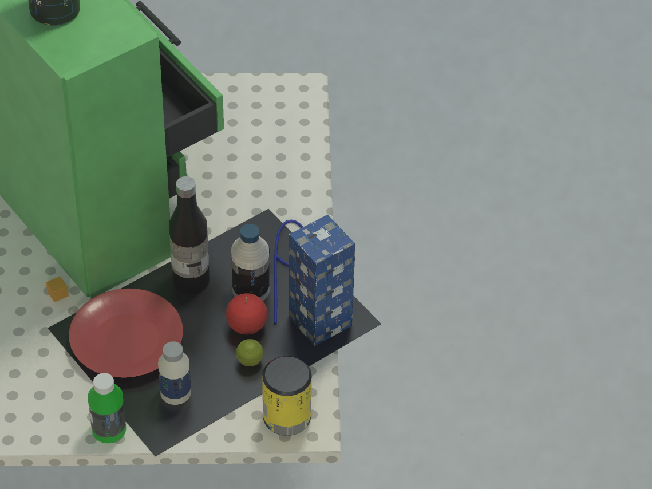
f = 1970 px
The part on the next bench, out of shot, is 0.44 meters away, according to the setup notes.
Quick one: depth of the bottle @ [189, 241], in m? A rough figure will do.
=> That's 3.1 meters.
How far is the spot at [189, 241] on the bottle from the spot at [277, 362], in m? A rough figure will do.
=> About 0.3 meters apart.
